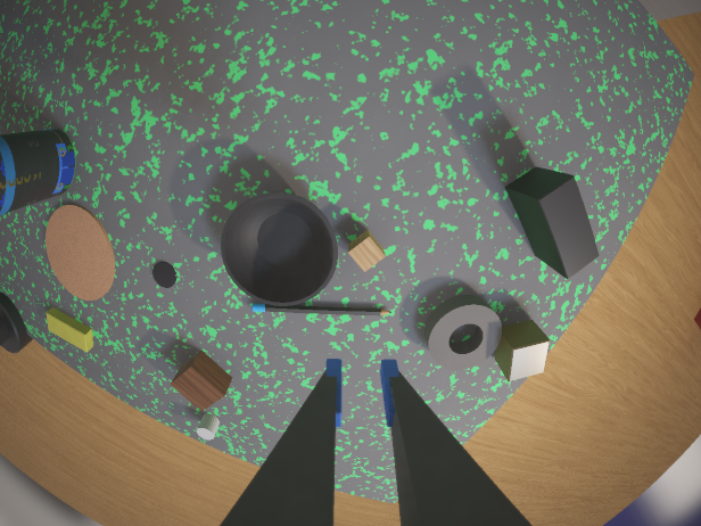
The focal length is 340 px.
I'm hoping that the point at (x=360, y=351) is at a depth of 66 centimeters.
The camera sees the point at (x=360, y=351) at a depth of 30.3 centimeters.
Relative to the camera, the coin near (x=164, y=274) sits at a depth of 27.3 centimeters.
